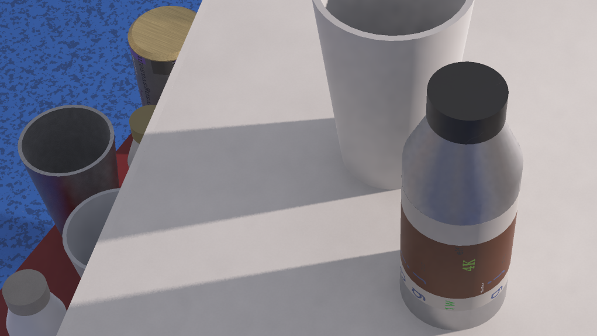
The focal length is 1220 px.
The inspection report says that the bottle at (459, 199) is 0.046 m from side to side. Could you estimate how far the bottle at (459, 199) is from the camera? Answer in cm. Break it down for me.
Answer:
Physical size = 4.6 cm, as given
Opposite edges: (401, 193), (518, 197)
Size in the image = sqrt((518 - 401)^2 + (197 - 193)^2) = 117 px
Distance = focal length * physical size / size in the image = 1220 * 4.6 / 117 = 48.0 cm
